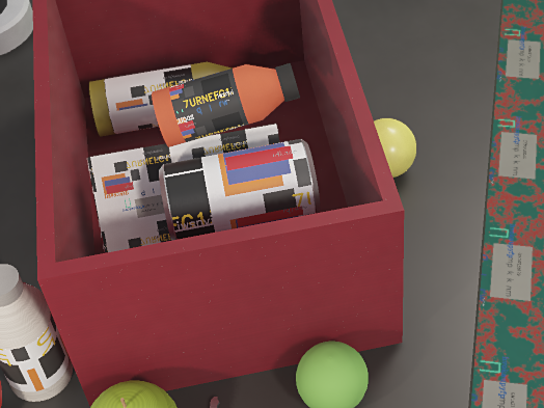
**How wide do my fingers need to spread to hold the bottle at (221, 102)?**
Approximately 4.7cm

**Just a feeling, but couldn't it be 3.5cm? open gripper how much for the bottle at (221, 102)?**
Approximately 4.7cm

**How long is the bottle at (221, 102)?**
Approximately 11.5cm

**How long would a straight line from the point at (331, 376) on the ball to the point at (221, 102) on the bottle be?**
Approximately 23.5cm

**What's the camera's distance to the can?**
Approximately 81.1cm

